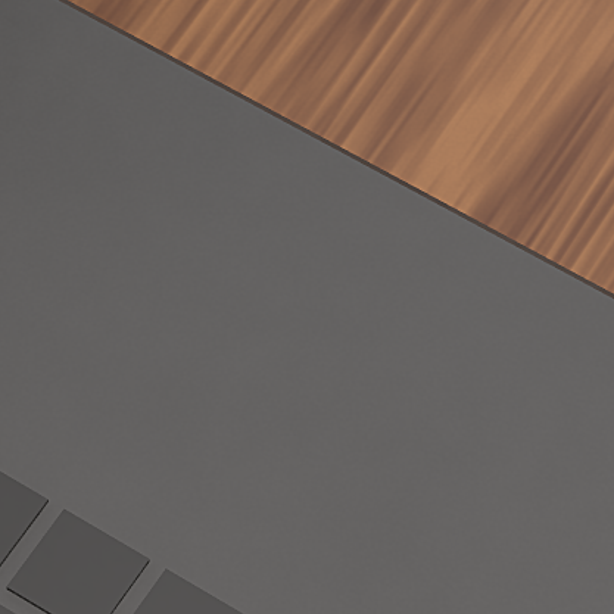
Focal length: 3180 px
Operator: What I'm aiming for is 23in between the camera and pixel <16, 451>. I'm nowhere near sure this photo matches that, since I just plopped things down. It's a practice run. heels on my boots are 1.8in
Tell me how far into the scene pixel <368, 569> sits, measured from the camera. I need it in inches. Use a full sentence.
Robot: The depth of pixel <368, 569> is 19.4in.
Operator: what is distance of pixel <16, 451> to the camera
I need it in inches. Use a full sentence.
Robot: Relative to the camera, pixel <16, 451> sits at a depth of 19.7in.
